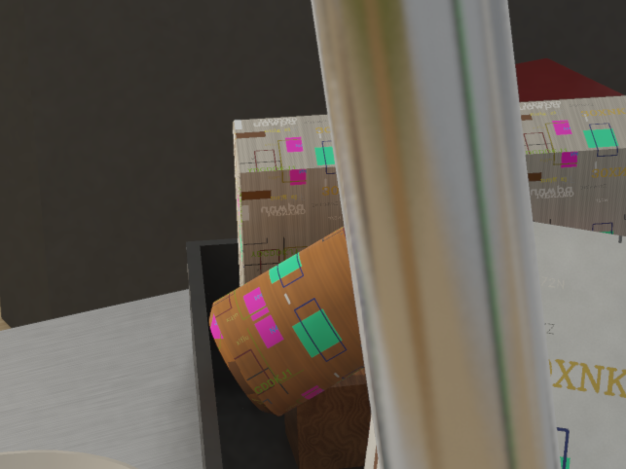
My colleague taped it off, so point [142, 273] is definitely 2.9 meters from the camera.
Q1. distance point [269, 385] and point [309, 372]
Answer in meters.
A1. 0.02 meters

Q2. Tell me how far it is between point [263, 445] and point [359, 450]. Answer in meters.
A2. I get 0.06 meters.

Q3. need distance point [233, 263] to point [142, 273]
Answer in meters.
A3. 1.45 meters

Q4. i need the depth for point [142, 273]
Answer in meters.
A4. 2.9 meters.

